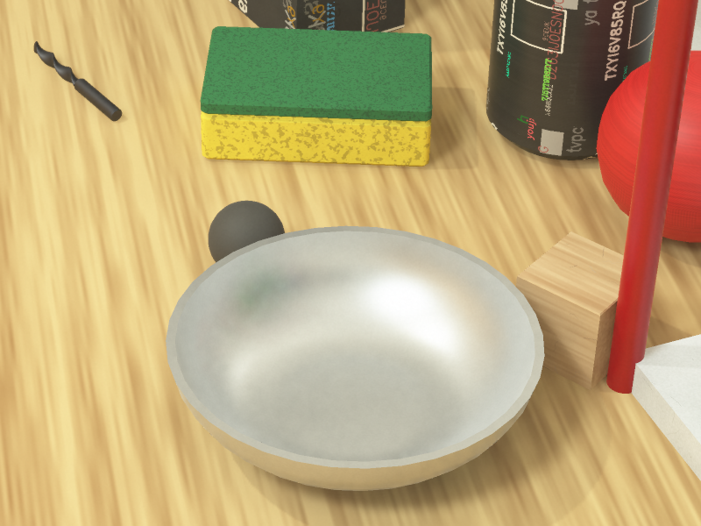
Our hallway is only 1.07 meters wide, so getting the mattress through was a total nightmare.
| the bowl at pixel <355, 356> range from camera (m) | 0.659 |
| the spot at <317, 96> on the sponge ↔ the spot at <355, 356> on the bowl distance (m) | 0.129 |
